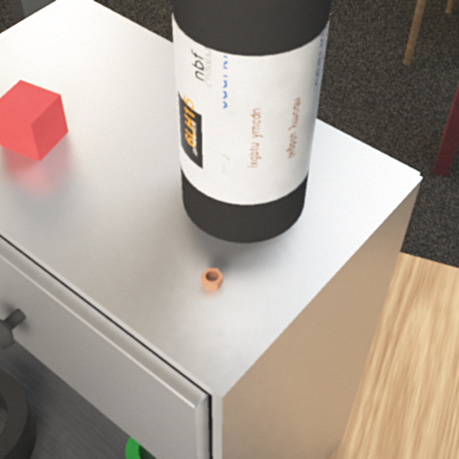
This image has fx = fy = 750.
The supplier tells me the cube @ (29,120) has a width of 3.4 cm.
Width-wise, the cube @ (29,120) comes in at 3.4 cm.
